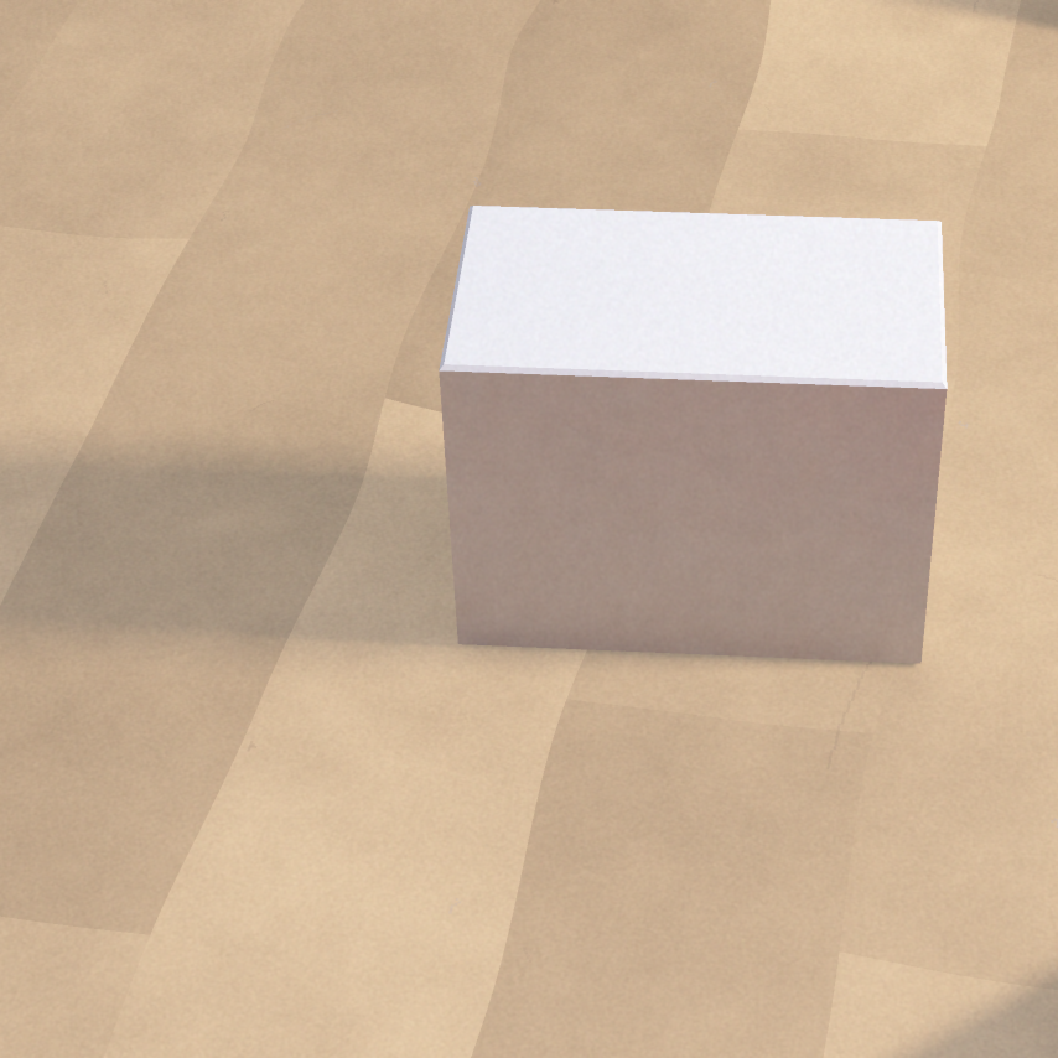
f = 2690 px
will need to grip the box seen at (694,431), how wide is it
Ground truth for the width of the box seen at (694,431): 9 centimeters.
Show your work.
Physical span ≈ 9.0 cm (from the question)
Answer: 9.0 cm
